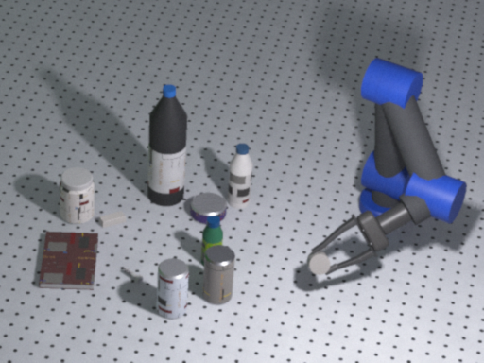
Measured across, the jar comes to 0.08 m.
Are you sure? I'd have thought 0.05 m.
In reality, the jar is 0.08 m wide.
